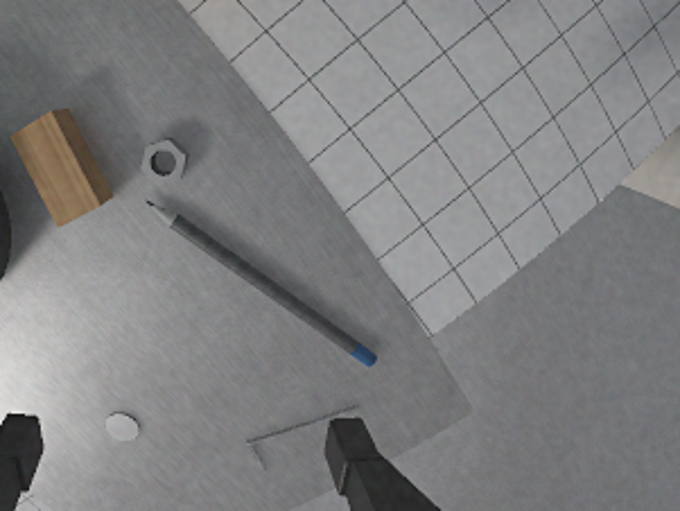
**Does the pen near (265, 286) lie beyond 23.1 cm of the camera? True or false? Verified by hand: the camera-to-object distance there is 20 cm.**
False

